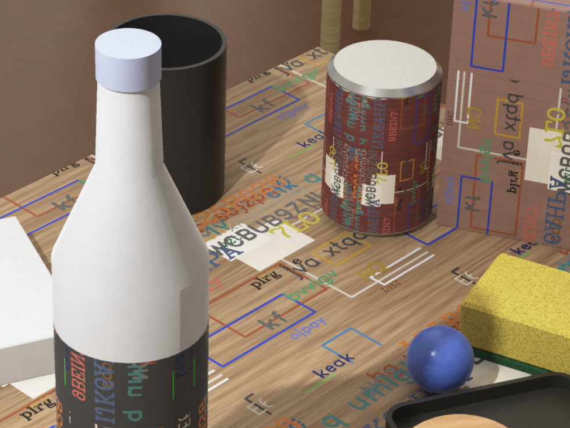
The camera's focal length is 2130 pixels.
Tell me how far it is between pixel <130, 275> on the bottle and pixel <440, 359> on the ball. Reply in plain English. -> Going straight from pixel <130, 275> on the bottle to pixel <440, 359> on the ball covers 28.8 cm.
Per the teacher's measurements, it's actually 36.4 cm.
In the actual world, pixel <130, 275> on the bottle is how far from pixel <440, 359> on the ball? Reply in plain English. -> The distance from pixel <130, 275> on the bottle to pixel <440, 359> on the ball is 36.4 cm.
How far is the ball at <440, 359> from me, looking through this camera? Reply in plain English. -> In camera coordinates, the ball at <440, 359> has a depth of 154.8 cm.
